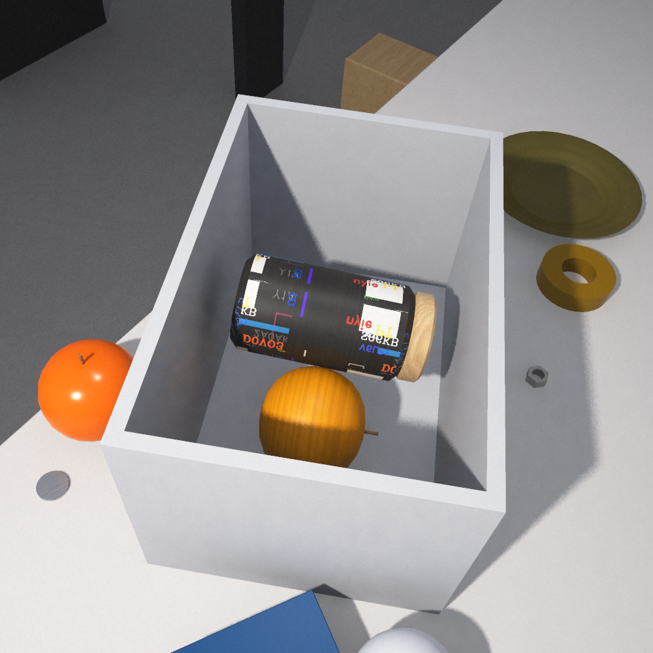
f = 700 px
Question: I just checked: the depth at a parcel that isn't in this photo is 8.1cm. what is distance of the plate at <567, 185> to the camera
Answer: 74.4cm

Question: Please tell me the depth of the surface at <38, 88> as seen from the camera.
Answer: 215cm

